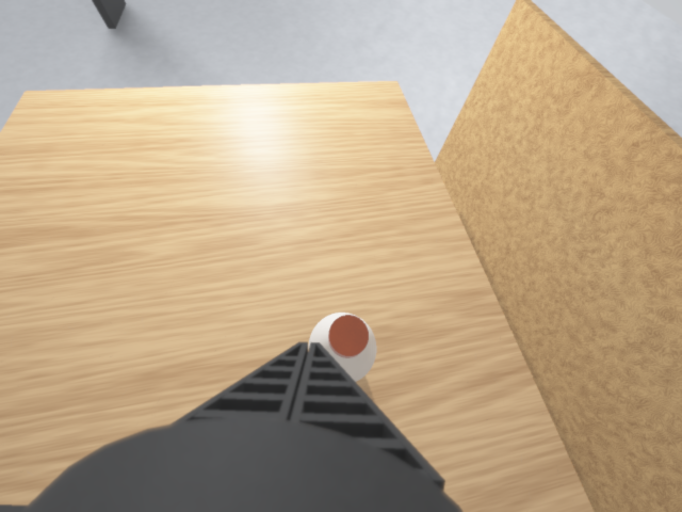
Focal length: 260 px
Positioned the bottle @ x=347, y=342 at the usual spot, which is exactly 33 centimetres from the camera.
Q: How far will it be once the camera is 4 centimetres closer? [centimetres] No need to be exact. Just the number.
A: 29
